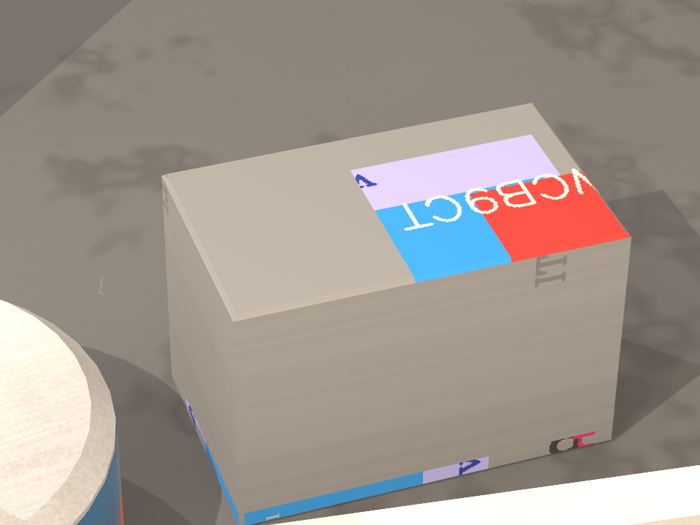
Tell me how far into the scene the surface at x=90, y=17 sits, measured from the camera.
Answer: 22.7 inches
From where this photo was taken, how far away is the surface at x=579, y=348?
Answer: 17.2 inches
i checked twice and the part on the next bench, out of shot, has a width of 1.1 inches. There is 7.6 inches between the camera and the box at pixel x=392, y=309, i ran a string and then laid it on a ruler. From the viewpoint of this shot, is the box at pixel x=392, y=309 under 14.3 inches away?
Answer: yes
